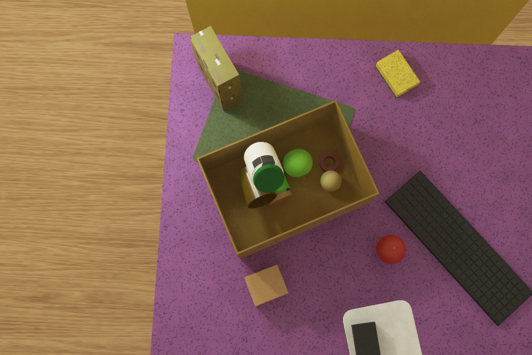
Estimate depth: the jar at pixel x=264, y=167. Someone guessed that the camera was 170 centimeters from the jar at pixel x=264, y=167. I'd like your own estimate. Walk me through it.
True span ≈ 7.9 cm
Opposite edges: (248, 172), (279, 161)
Span in pixels = √((279 - 248)² + (172 - 161)²) = 33 px
Focal length ≈ 650 px
Depth = focal length · true span / span in pixels = 650 · 7.9 / 33 = 155.6 cm
